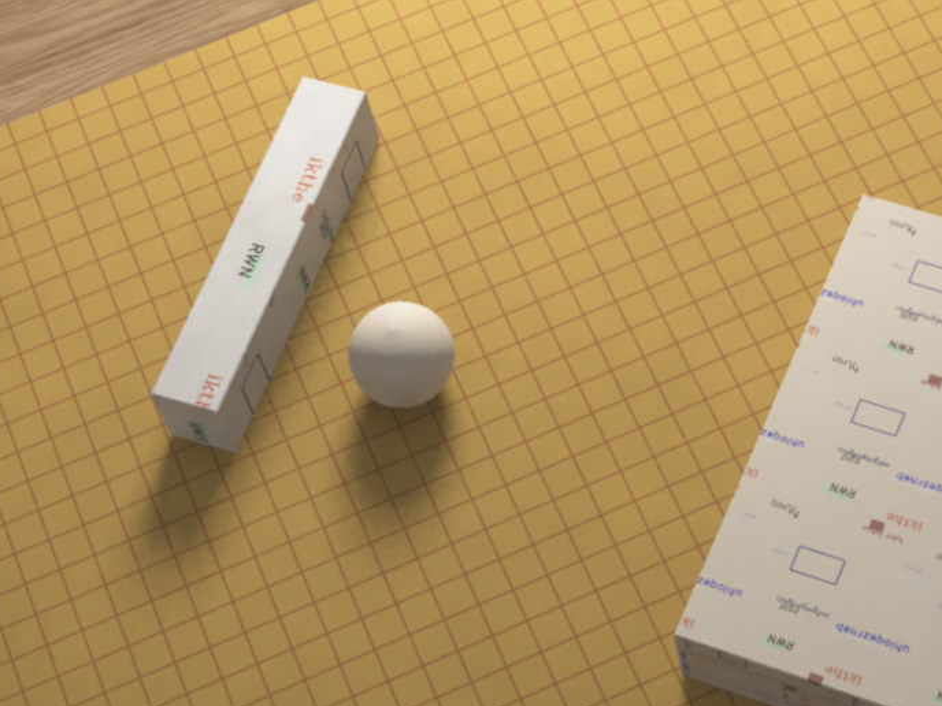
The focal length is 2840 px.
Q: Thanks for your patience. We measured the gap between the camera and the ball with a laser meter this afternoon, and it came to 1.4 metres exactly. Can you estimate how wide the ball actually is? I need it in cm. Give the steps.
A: Distance from the camera = 140.0 cm, as given
Endpoints: (348, 355), (453, 355)
Size in the image = 453 - 348 = 105 px
True size = distance from the camera * size in the image / focal length = 140.0 * 105 / 2840 = 5.2 cm
